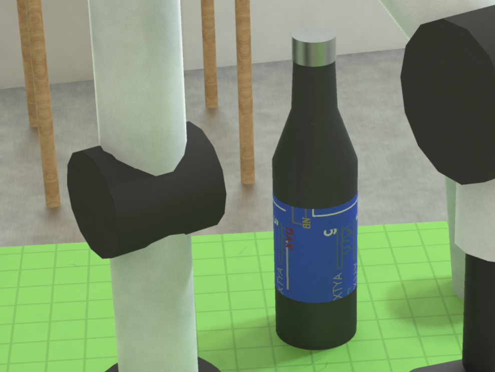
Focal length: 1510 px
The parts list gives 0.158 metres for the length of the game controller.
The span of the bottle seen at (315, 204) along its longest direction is 0.236 metres.
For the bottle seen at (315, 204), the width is 0.059 metres.
